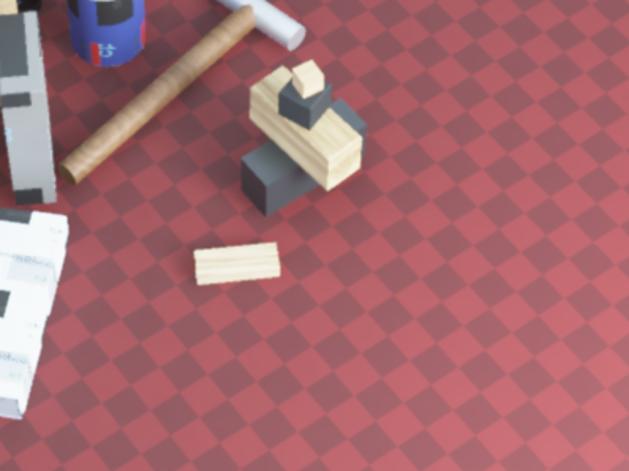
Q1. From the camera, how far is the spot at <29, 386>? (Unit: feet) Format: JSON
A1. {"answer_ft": 6.3}

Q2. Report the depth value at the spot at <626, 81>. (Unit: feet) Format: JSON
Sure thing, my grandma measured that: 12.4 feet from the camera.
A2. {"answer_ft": 12.4}

